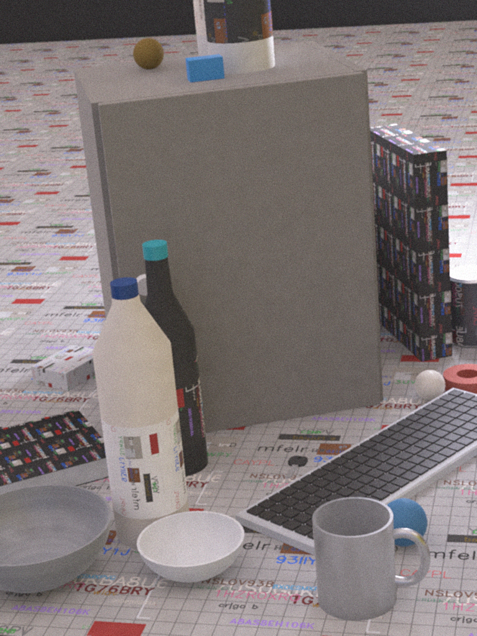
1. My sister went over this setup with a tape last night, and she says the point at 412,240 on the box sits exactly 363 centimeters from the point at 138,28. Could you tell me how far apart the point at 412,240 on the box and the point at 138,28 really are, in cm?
363
